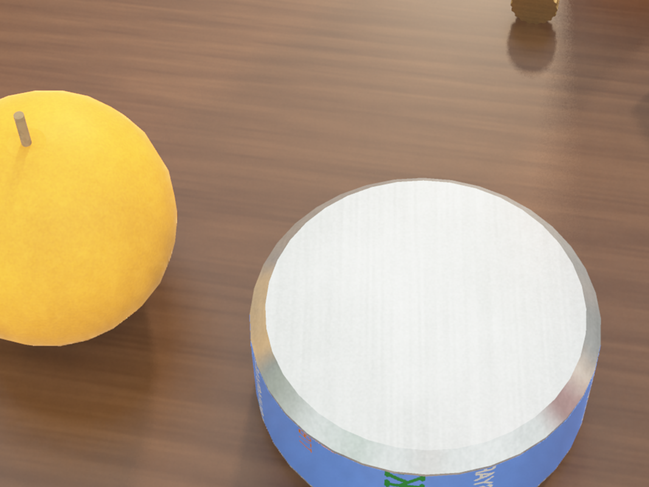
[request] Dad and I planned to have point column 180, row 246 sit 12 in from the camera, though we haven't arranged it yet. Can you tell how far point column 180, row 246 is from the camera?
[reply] 16 in.
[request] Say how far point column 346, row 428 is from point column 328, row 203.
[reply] 3 in.
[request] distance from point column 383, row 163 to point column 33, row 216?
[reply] 5 in.
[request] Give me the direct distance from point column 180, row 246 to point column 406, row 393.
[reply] 4 in.
